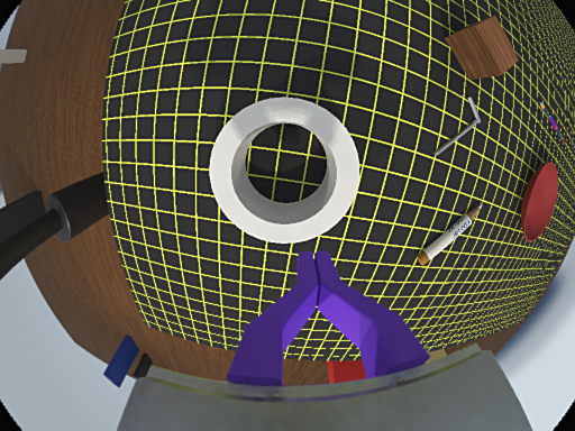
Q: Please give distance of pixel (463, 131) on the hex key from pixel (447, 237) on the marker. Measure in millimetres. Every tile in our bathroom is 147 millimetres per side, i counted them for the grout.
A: 124 millimetres
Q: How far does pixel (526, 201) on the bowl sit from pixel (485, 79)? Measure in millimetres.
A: 183 millimetres
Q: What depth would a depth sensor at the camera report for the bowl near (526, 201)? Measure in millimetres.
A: 166 millimetres
